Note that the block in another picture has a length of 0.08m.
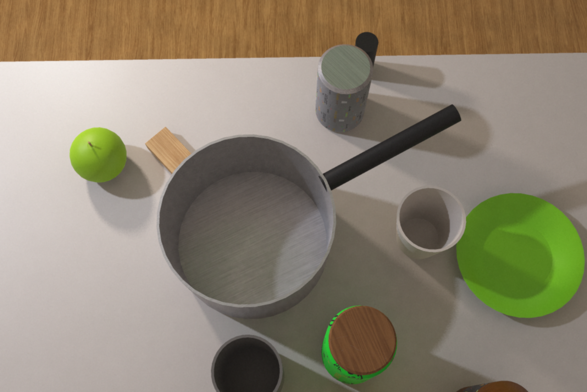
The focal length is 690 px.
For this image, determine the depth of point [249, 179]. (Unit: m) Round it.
Around 0.89m.
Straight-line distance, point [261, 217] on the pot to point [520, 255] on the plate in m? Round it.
I get 0.33m.
